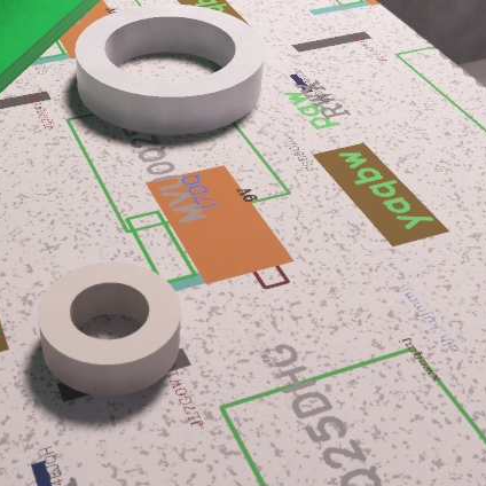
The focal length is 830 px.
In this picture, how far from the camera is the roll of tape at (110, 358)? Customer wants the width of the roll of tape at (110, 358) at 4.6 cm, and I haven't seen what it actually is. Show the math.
True size: about 5.5 cm
Edge pixels: (39, 328), (179, 328)
Apparent size = 179 - 39 = 140 px
Depth = focal length * true size / apparent size = 830 * 5.5 / 140 = 32.6 cm
